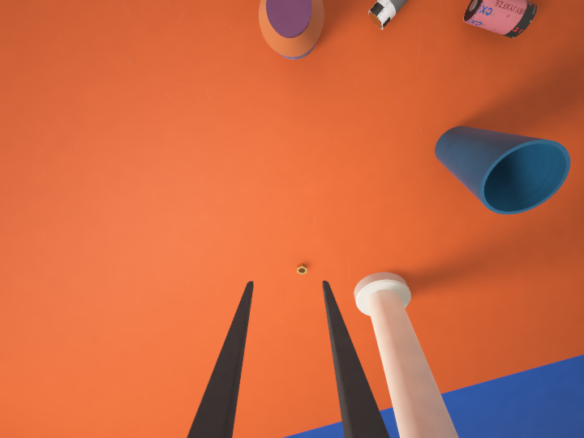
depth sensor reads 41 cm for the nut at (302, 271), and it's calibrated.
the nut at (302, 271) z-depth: 41 cm.
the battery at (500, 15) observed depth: 22 cm.
